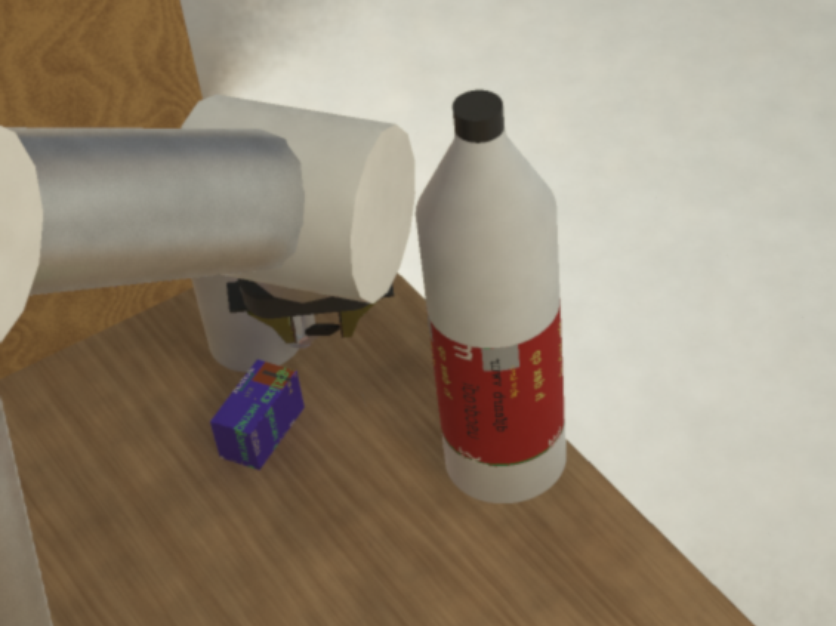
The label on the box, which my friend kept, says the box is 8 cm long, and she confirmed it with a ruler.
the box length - 8 cm
